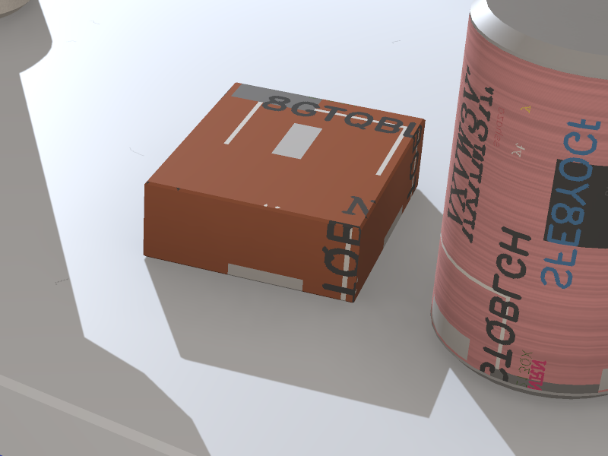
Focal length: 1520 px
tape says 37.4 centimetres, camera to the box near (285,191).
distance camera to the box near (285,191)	37.4 centimetres
